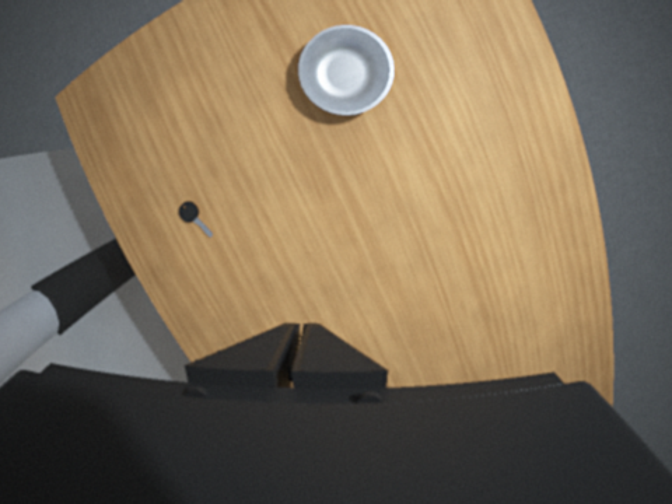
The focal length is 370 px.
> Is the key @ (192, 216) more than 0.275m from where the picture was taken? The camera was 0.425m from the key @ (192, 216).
yep
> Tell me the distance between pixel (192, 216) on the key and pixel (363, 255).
0.212m
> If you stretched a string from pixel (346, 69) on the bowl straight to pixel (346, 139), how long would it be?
0.079m
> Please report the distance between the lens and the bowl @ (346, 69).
0.373m
